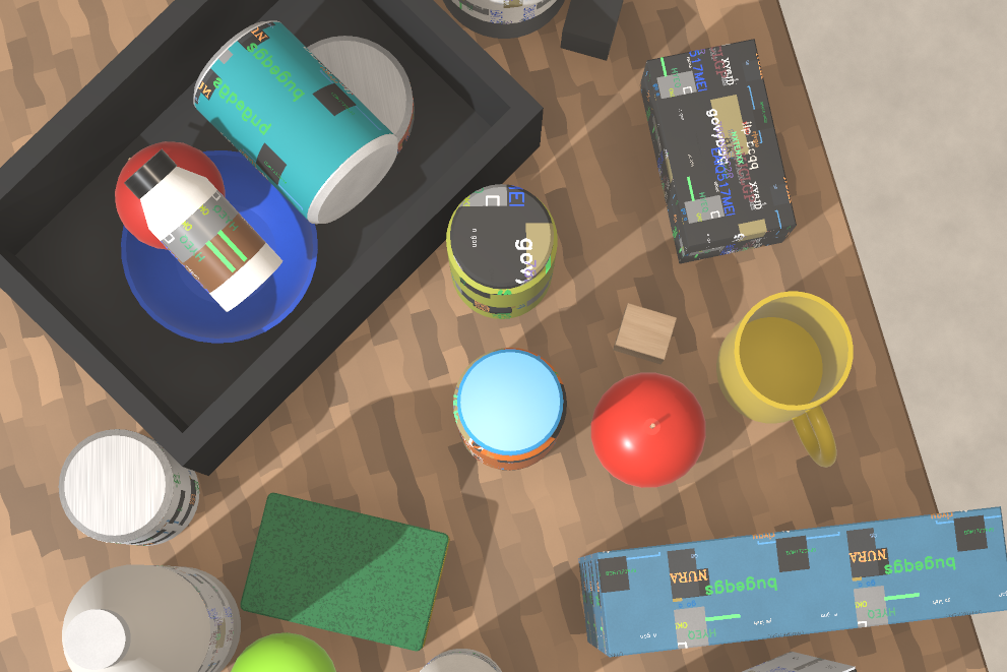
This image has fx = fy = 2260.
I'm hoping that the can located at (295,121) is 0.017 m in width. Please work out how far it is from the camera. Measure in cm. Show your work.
Real span ≈ 7.2 cm
Opposite edges: (252, 163), (336, 78)
Apparent span = √((336 - 252)² + (163 - 78)²) = 120 px
Depth = focal length · real span / apparent span = 2260 · 7.2 / 120 = 135.6 cm
